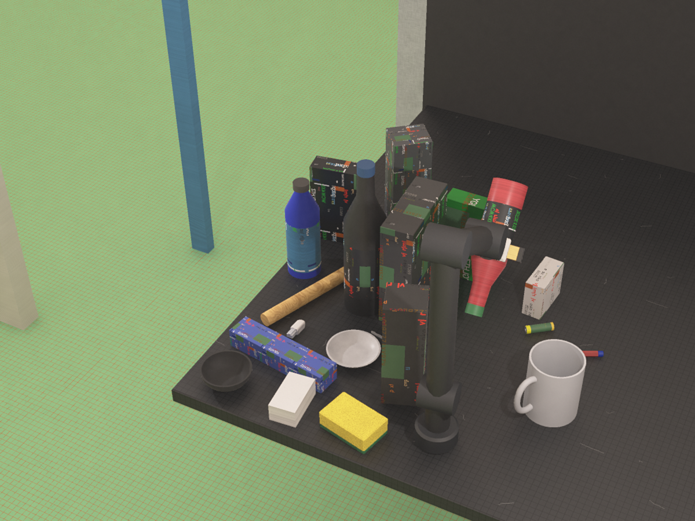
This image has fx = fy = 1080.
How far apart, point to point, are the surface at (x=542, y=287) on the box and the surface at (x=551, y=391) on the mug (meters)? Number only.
0.26
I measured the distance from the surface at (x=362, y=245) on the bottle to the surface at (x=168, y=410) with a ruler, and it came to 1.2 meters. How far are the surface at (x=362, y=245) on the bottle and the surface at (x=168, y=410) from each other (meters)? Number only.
1.2
